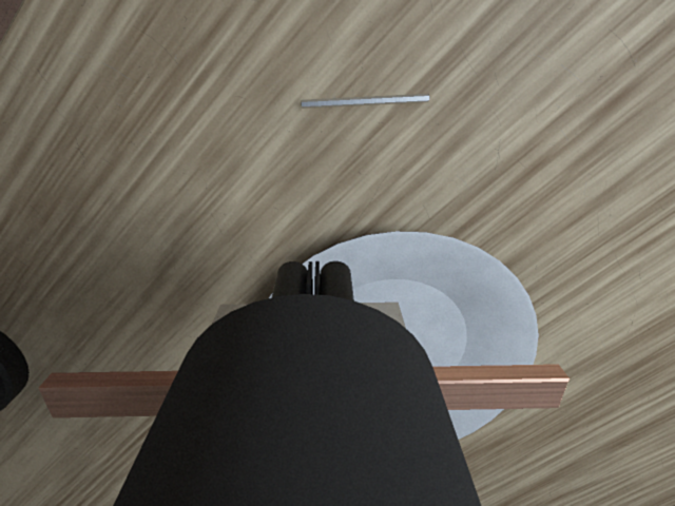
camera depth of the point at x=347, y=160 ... 0.228 metres.
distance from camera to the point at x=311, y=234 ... 0.249 metres.
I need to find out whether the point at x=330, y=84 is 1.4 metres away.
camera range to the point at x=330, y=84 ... 0.209 metres.
